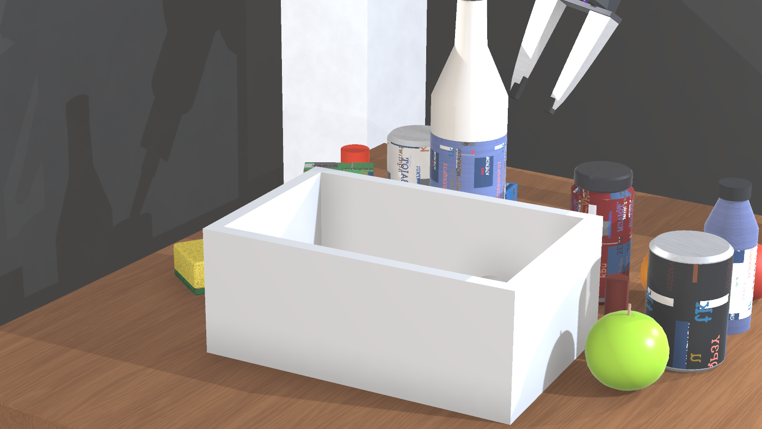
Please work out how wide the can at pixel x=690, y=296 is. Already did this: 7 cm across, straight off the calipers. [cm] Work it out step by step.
Physical span = 7.0 cm (as stated)
Answer: 7.0 cm
